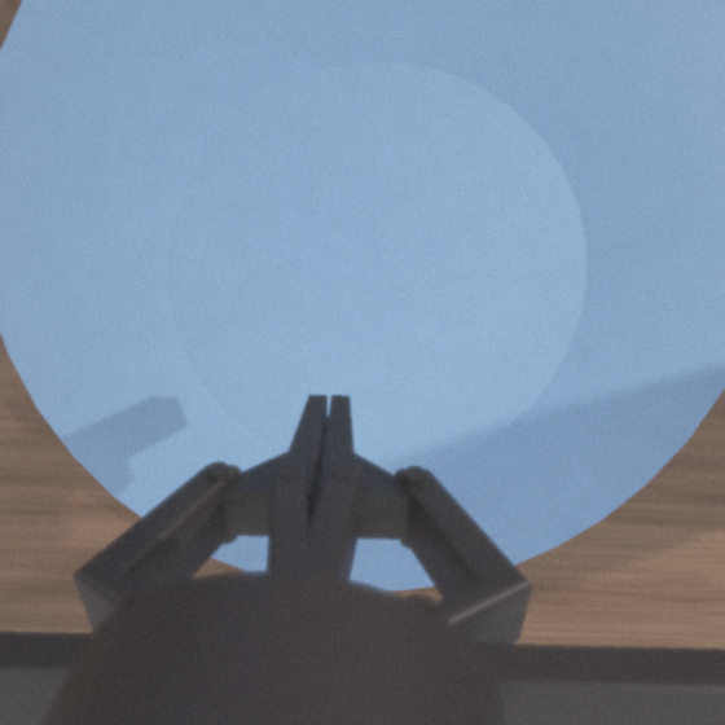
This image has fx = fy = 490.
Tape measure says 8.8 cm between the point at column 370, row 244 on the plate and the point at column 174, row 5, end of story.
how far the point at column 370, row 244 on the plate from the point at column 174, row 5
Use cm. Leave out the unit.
8.8
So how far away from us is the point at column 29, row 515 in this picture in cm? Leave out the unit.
22.6
